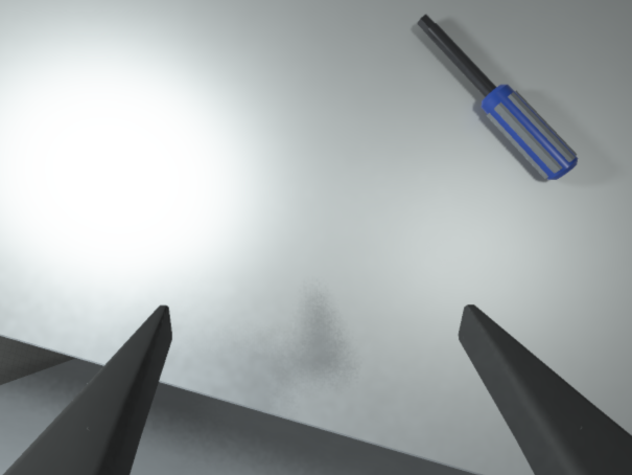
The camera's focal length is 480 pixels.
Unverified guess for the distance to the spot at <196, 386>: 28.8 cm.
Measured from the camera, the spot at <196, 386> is 36.5 cm away.
